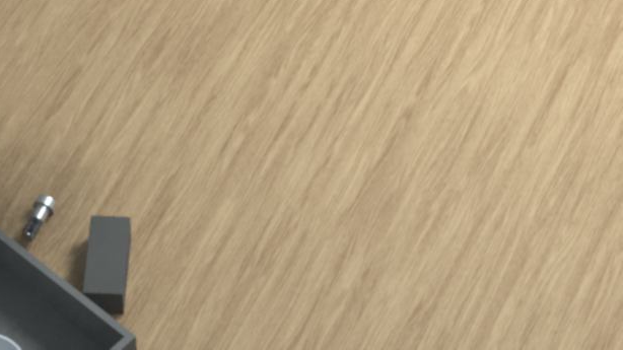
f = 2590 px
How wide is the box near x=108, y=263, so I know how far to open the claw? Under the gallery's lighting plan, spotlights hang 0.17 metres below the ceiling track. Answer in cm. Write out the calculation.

Depth ≈ 340.4 cm
Opposite edges: (86, 262), (127, 266)
Apparent size = sqrt((127 - 86)^2 + (266 - 262)^2) = 41 px
Actual size = depth * apparent size / focal length = 340.4 * 41 / 2590 = 5.4 cm
